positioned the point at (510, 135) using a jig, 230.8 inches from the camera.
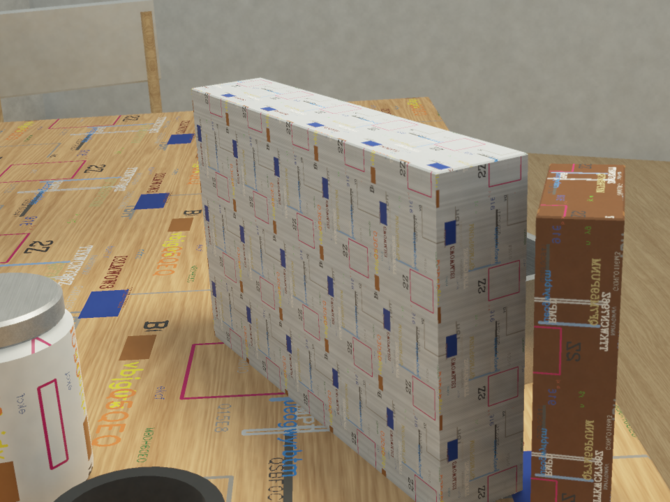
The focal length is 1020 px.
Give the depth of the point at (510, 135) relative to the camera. 230.8 inches
